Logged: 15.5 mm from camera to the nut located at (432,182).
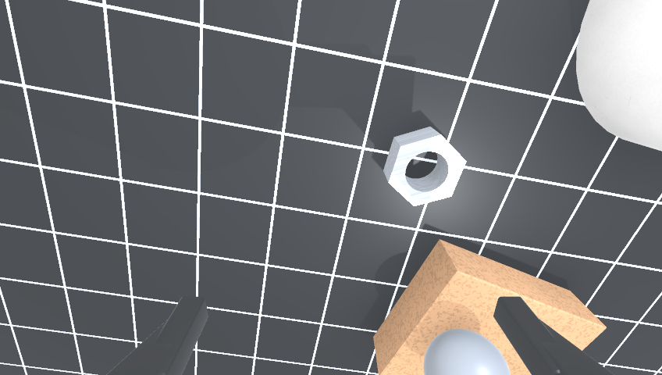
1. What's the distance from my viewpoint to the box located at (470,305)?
16.1 cm
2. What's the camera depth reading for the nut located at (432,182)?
15.5 mm can't be right. It looks like about 15.5 cm.
